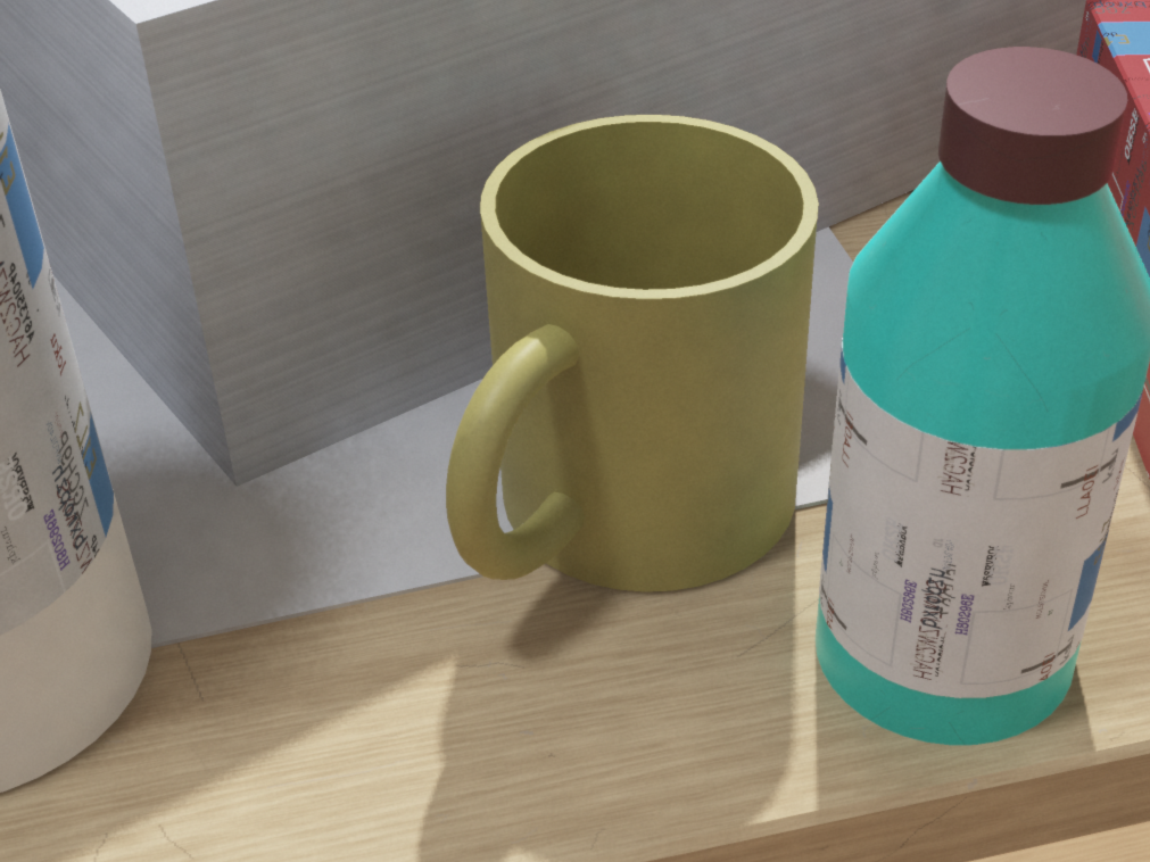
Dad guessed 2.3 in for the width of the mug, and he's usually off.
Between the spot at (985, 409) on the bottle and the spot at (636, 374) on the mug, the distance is 3.1 in.
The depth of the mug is 13.7 in.
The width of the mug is 2.7 in.
